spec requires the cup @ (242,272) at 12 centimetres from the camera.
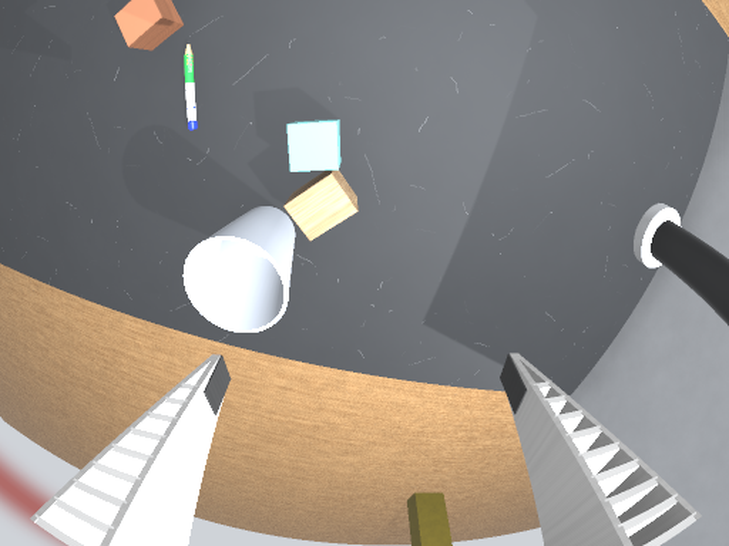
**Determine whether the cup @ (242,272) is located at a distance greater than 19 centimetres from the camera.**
yes

